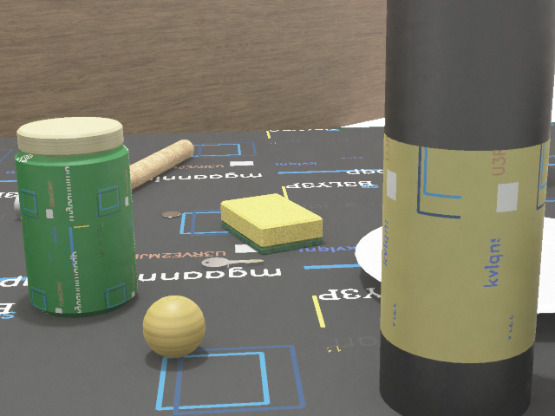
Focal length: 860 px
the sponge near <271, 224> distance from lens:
29.3 inches.
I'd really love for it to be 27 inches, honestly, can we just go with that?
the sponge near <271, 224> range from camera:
29.3 inches.
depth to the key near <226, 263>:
28.1 inches.
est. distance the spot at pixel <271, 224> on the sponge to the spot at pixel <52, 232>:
8.2 inches.
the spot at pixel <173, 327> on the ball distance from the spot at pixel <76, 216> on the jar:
4.6 inches.
